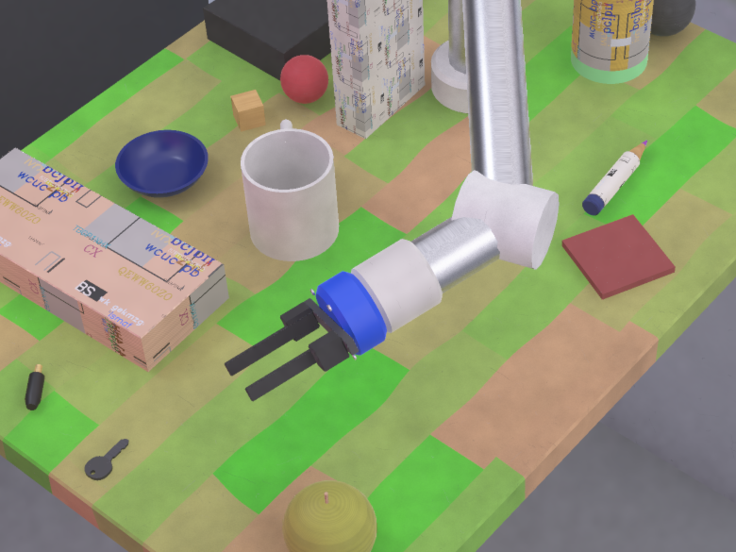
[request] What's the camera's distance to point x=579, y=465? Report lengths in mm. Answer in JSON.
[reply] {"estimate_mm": 2129}
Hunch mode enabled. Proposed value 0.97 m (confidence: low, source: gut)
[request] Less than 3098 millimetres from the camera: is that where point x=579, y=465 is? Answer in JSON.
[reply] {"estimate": true}
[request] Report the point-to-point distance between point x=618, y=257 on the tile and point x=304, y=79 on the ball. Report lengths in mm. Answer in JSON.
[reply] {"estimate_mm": 327}
